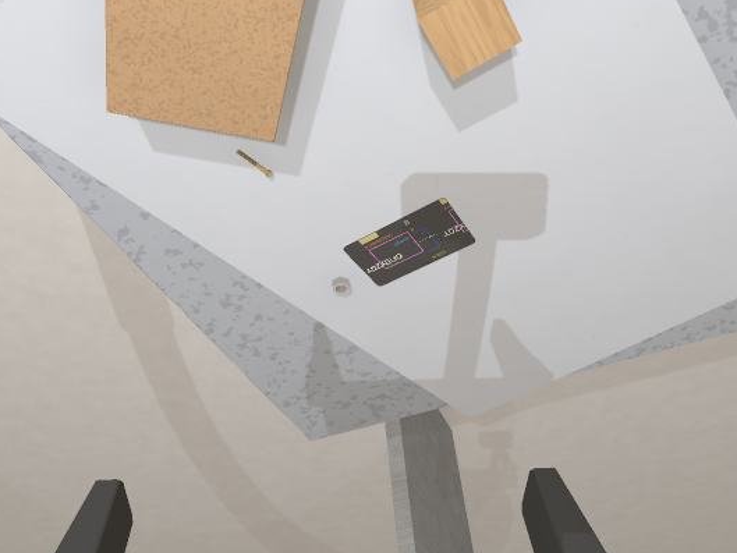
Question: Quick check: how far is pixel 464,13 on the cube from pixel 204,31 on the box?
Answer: 12.8cm

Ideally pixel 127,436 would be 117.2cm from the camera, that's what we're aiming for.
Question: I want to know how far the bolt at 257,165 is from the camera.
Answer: 41.7cm

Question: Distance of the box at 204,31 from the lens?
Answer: 31.8cm

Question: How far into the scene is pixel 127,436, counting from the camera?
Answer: 219.2cm

